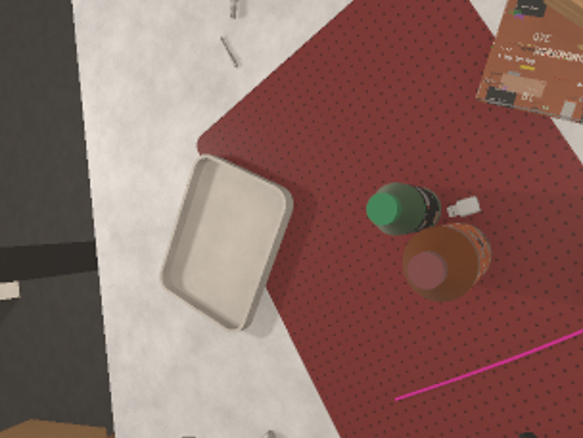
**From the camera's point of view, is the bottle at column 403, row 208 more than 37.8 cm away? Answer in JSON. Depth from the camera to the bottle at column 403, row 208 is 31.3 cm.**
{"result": false}

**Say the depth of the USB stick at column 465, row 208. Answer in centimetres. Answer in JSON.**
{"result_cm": 36.9}

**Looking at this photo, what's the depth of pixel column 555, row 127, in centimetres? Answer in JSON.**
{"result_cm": 33.6}

